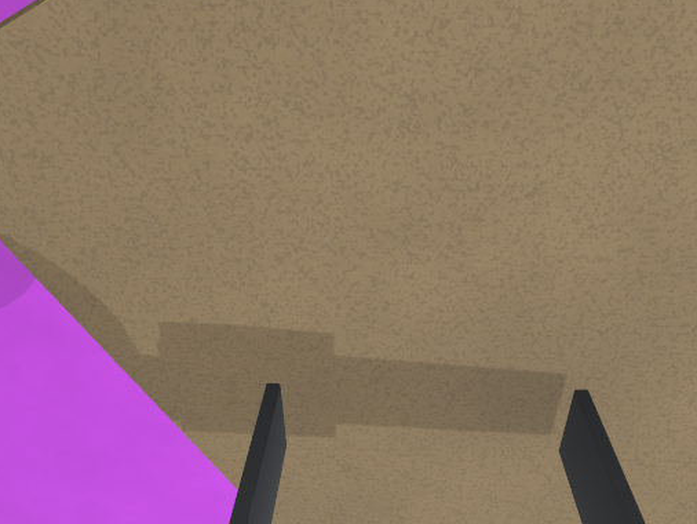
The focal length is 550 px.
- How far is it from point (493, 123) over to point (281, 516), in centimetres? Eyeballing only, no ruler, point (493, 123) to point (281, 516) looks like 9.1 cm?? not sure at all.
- 12.3 cm.
